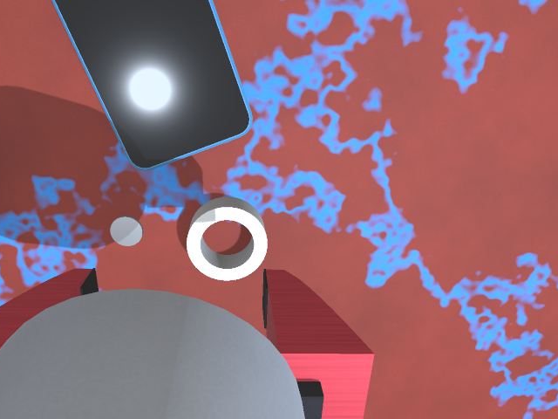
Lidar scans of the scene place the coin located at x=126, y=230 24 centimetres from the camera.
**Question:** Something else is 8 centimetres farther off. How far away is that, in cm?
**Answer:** 32 centimetres

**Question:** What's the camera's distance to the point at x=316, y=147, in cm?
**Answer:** approximately 23.9 centimetres

